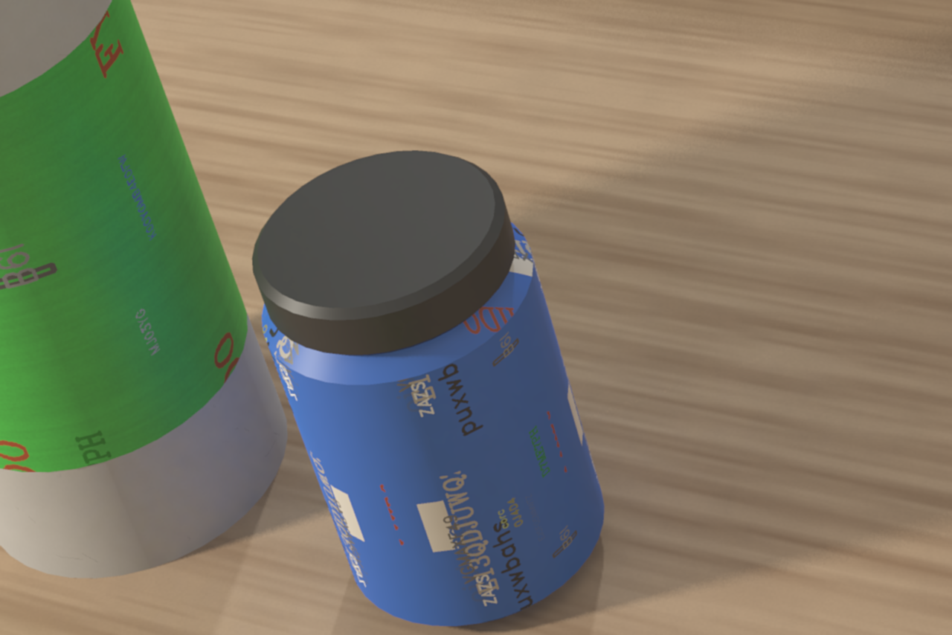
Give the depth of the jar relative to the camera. 72.9cm
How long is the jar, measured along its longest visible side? 12.1cm
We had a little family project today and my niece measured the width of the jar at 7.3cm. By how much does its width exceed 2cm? 5.3cm
